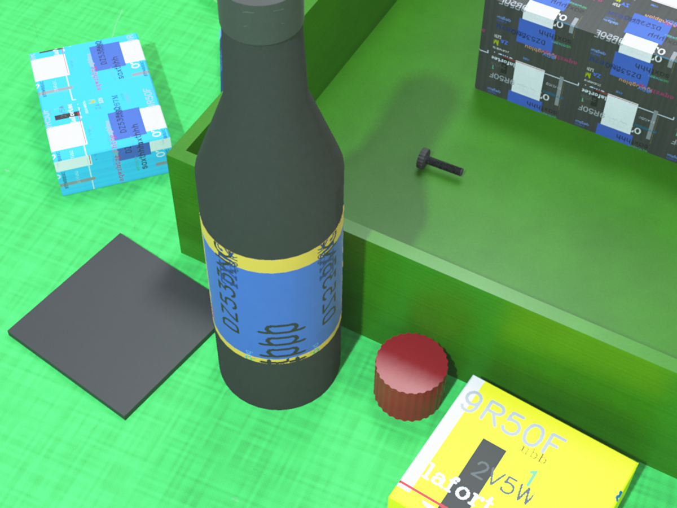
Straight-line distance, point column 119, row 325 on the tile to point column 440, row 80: 24.8 cm.
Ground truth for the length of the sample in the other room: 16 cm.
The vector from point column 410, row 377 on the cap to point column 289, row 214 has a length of 12.7 cm.
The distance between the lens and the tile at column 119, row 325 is 57.9 cm.
